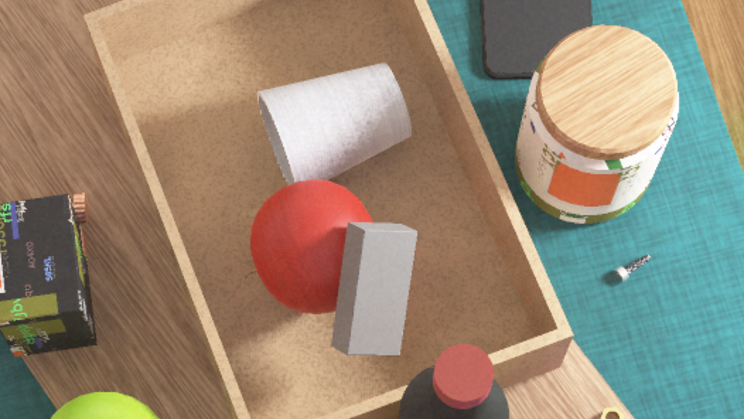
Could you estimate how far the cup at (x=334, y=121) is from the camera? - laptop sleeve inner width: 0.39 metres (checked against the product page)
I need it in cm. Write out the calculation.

Actual span ≈ 8.7 cm
Edges: (271, 140), (406, 109)
Span in pixels = √((406 - 271)² + (140 - 109)²) = 139 px
Focal length ≈ 2070 px
Depth = focal length · actual span / span in pixels = 2070 · 8.7 / 139 = 129.6 cm
